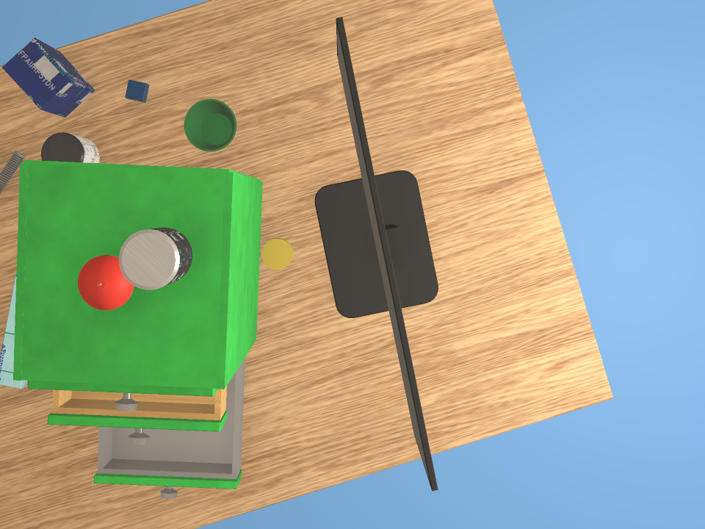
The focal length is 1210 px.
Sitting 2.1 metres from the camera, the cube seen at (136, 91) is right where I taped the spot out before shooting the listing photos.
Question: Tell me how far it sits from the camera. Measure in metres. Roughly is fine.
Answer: 2.1

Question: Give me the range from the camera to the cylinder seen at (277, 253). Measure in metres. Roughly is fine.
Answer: 2.1

